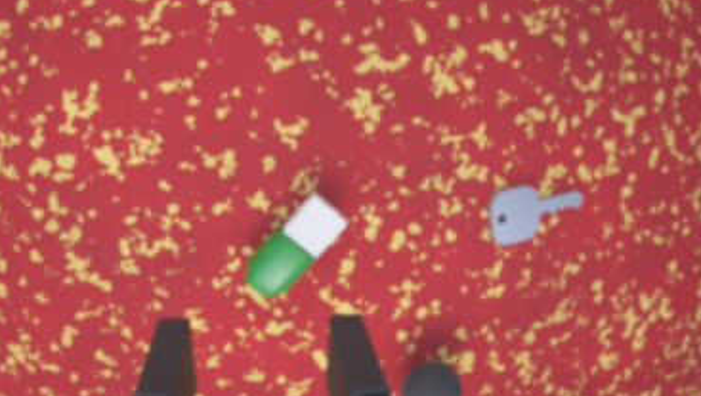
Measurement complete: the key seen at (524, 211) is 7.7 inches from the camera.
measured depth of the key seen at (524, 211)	7.7 inches.
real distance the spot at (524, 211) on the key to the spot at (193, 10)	5.9 inches.
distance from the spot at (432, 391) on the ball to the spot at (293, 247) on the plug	3.2 inches.
